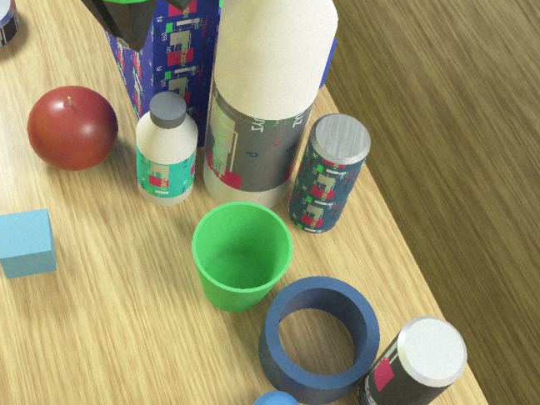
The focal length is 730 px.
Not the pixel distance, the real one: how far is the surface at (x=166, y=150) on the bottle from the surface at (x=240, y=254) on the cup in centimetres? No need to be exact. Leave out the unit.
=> 13
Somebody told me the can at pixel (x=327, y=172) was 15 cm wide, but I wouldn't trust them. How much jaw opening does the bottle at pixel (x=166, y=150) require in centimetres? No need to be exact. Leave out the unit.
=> 5
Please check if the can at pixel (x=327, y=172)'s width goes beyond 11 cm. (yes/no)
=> no
